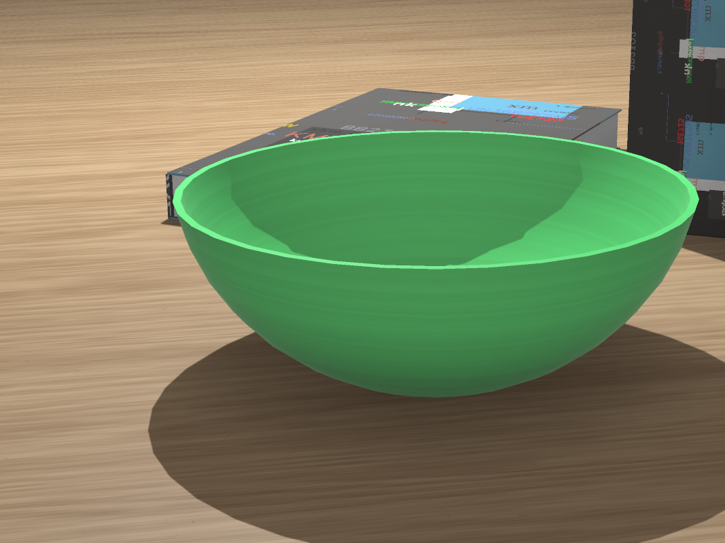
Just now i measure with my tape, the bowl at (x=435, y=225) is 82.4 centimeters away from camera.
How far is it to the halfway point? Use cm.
41.2 centimeters
